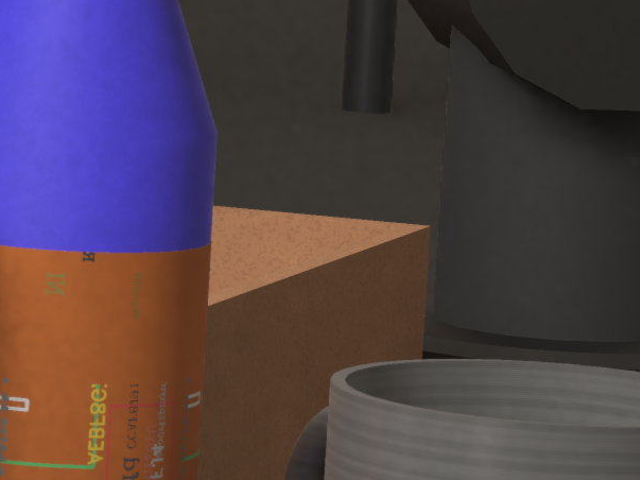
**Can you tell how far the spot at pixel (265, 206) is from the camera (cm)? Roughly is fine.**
207

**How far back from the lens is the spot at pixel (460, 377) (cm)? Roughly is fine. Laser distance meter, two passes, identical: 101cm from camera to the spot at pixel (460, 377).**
101

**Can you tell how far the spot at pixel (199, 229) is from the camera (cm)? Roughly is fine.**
96

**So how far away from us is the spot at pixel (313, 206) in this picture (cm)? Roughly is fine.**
209

